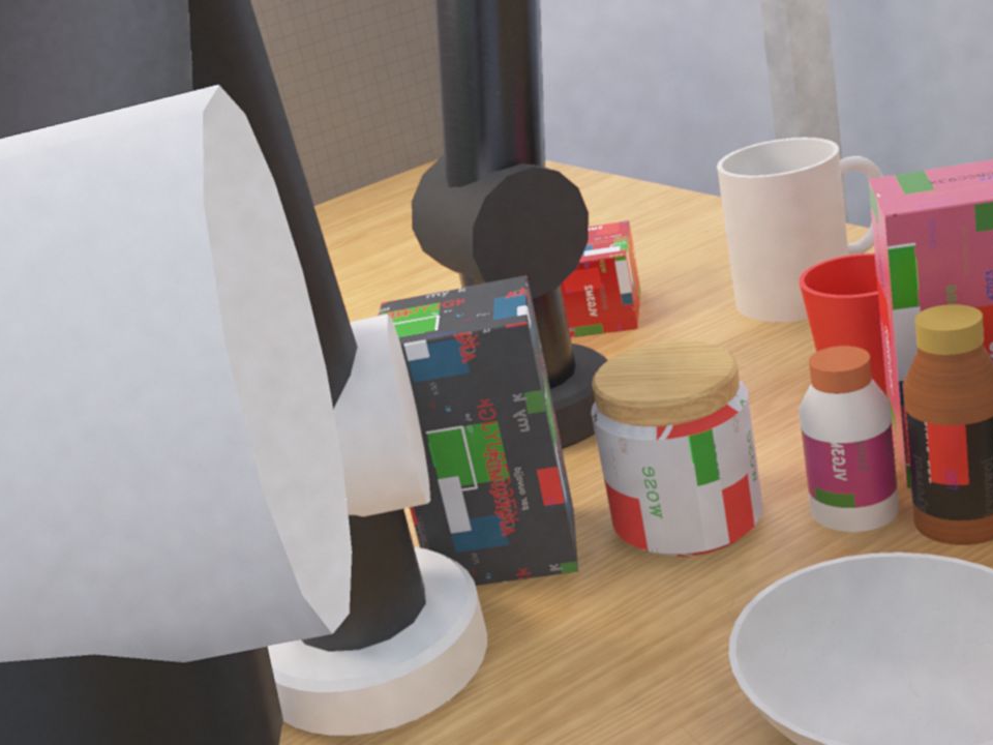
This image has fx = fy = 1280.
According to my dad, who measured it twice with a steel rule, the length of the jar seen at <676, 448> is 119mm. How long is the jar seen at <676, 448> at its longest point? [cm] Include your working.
Real size = 11.9 cm (as stated)
No estimate is needed, so the answer is 11.9 cm.
